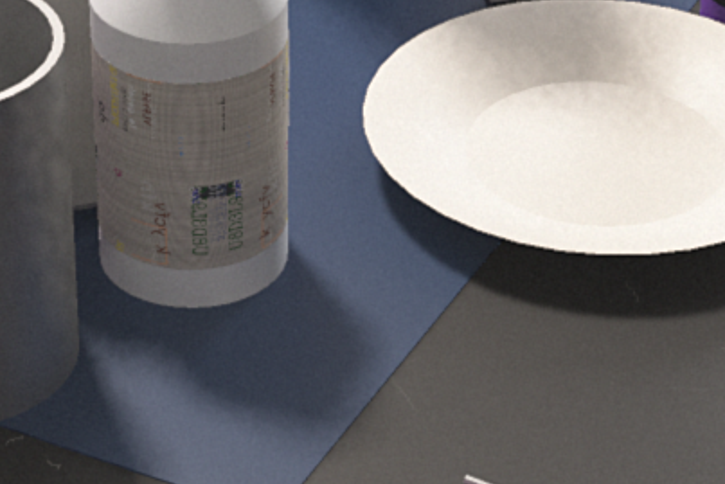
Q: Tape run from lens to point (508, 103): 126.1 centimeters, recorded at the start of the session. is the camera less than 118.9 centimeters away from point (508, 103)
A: no
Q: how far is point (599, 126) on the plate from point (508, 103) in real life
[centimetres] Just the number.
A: 4.2
